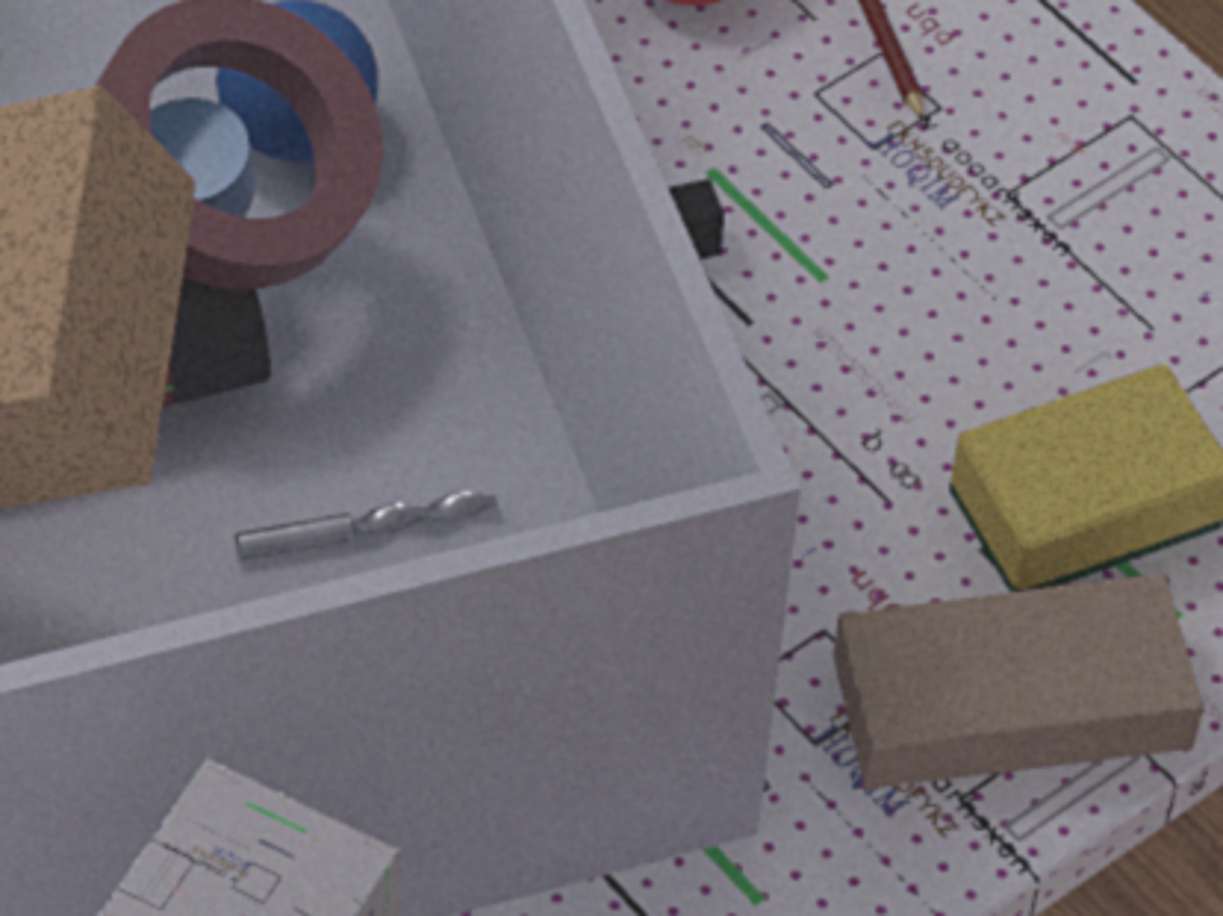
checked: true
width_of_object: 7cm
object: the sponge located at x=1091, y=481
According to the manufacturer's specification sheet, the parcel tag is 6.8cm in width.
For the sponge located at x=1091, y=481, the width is 7cm.
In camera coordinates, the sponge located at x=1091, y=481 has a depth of 181cm.
